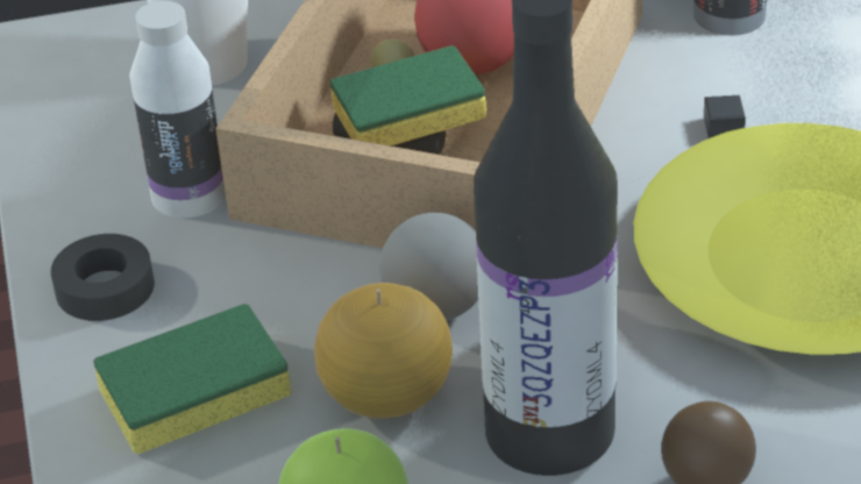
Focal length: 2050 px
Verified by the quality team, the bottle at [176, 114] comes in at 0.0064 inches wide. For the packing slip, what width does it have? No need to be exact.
Roughly 2 inches. The 0.0064 inches figure must have the wrong number or unit.
